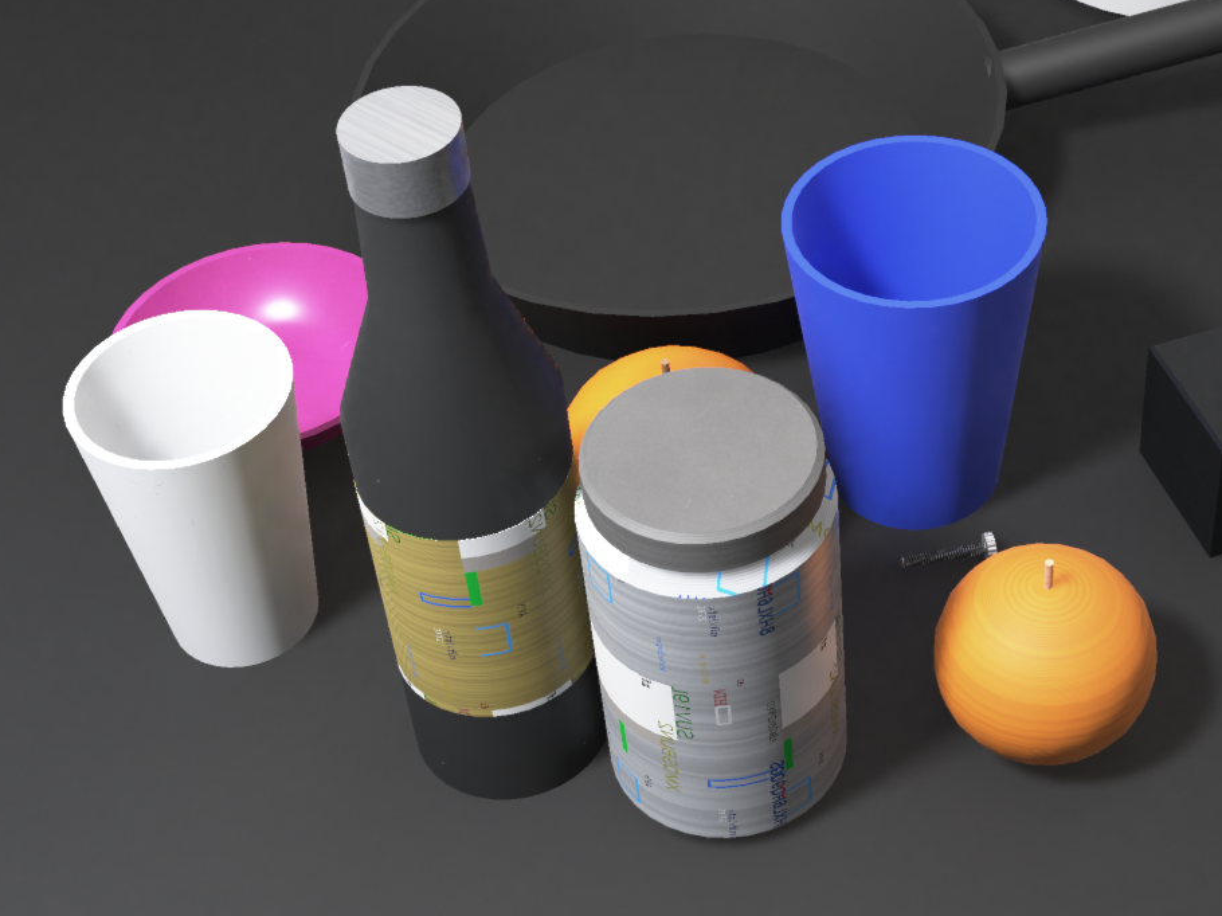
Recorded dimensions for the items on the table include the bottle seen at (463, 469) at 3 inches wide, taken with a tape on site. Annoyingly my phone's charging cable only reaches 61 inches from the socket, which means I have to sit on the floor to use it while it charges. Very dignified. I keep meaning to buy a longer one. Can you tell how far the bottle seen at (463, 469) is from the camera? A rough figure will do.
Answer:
33 inches
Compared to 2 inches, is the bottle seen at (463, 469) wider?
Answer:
yes
